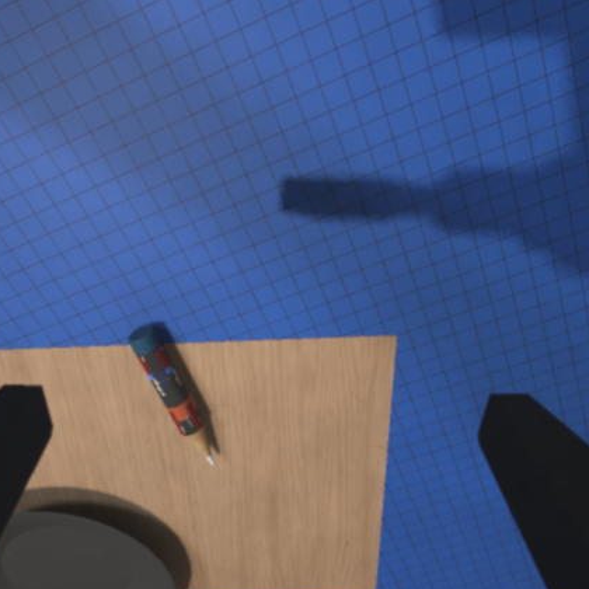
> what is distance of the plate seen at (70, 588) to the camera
Approx. 37 cm
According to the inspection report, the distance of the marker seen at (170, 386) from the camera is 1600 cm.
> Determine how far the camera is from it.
It looks closer to 27 cm, so I'd double-check that 1600 cm.
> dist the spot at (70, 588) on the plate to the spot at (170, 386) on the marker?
Approx. 23 cm
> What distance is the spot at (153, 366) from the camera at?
Approx. 26 cm
